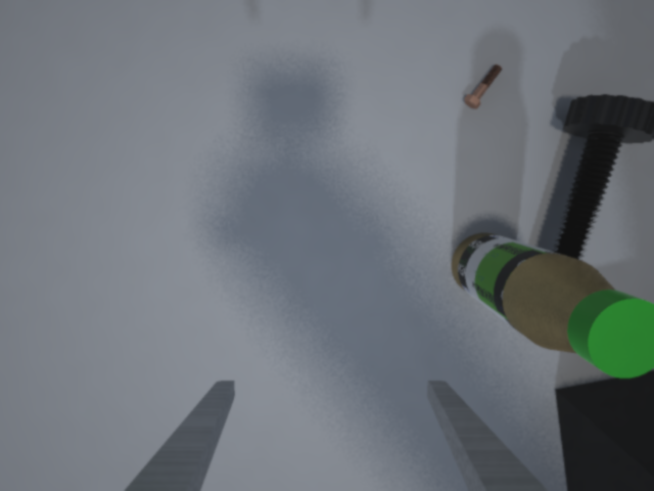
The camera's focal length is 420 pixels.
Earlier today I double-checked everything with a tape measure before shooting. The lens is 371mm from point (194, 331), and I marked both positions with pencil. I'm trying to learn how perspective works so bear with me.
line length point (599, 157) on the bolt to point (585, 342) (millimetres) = 187
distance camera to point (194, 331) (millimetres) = 371
